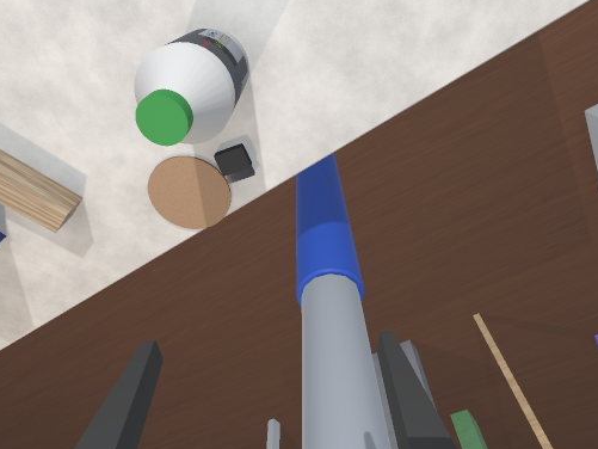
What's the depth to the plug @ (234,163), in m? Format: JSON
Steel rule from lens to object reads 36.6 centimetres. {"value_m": 0.366}
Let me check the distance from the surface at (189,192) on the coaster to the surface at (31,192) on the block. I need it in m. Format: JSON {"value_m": 0.147}
